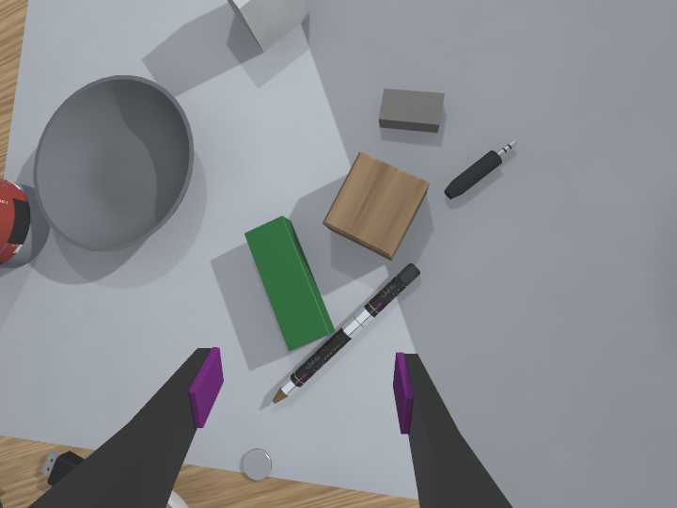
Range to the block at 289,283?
about 214 millimeters
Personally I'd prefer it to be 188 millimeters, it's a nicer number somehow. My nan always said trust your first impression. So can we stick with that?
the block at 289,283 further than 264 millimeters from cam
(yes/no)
no
